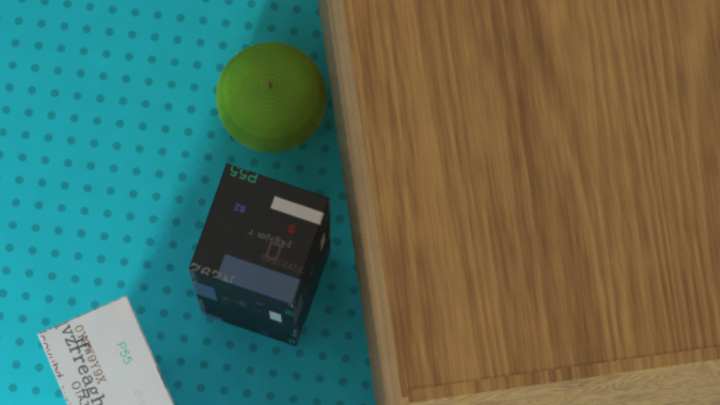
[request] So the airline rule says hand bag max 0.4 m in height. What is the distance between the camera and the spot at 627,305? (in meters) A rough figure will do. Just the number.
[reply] 1.6
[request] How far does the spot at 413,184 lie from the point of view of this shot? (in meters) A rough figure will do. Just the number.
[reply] 1.7
